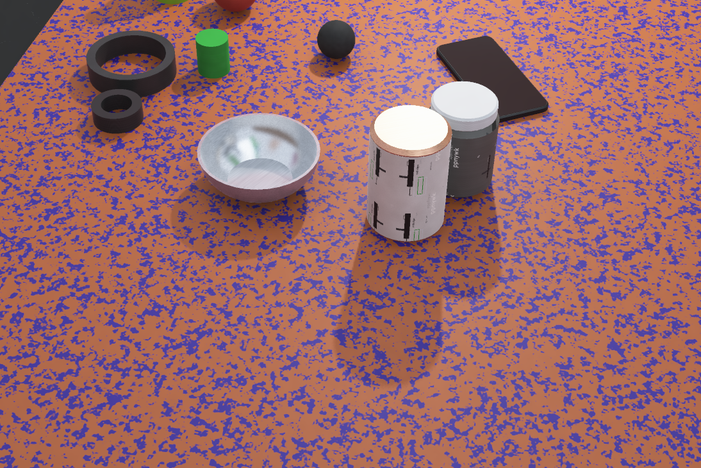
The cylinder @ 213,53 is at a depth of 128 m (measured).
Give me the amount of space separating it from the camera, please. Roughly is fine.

That 128 m doesn't fit this picture. I'd estimate 128 cm.

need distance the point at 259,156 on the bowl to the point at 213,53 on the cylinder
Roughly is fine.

16 cm

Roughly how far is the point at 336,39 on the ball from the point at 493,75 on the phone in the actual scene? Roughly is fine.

Looks like 18 cm.

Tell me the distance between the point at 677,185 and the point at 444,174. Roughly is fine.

I'd say 26 cm.

